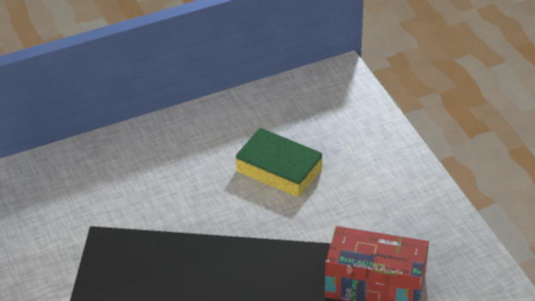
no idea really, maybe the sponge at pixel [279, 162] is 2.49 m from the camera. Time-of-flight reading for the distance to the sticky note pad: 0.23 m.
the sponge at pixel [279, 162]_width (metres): 0.07
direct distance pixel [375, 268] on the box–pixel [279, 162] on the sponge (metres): 0.26
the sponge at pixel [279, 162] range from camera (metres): 1.86
